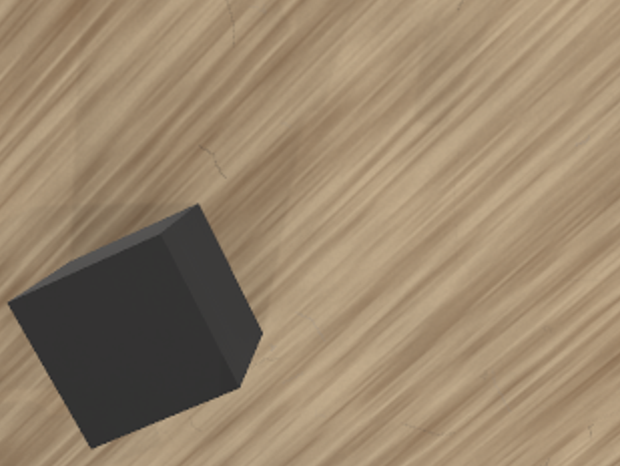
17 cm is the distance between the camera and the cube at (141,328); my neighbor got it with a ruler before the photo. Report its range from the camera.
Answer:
17 cm
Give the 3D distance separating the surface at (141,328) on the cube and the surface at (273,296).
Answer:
4.3 cm
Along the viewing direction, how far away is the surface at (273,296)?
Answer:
20.4 cm
